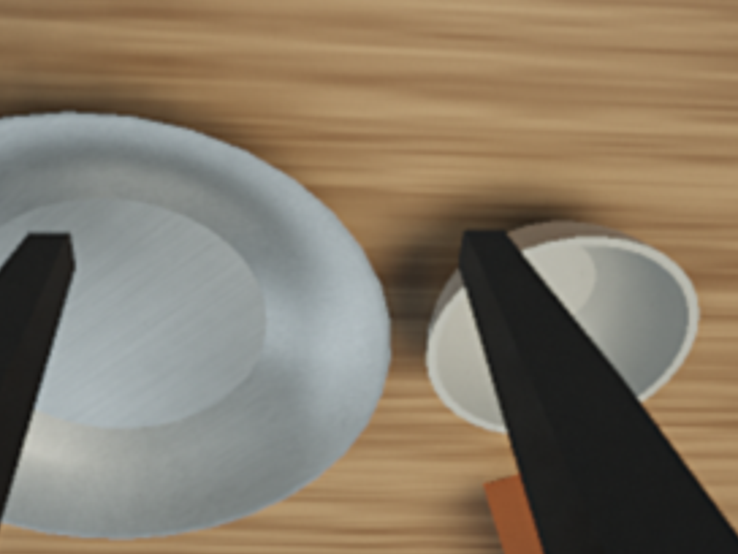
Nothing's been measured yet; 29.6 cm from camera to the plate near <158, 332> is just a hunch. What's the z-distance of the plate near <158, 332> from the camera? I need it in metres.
0.278 m.

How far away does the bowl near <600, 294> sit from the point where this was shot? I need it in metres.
0.293 m.

